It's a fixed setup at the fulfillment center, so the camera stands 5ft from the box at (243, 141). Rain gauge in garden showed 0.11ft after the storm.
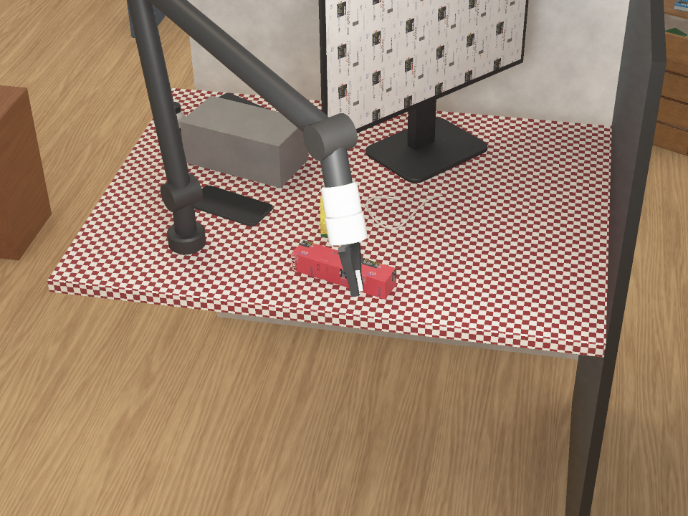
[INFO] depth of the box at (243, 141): 5ft
